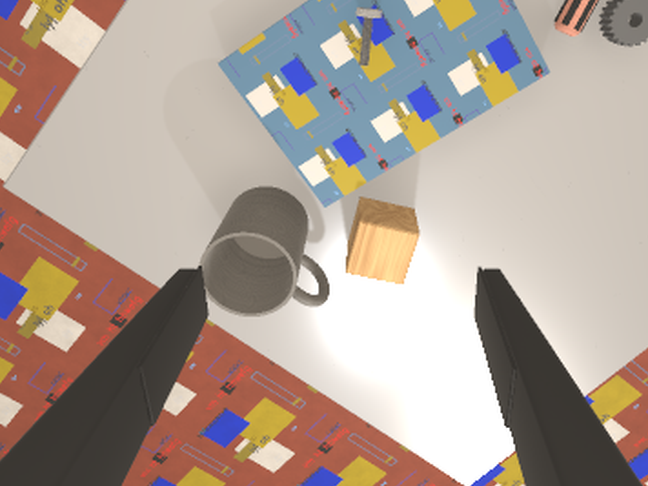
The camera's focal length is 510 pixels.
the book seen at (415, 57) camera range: 14.9 in.
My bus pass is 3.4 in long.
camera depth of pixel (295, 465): 69.7 in.
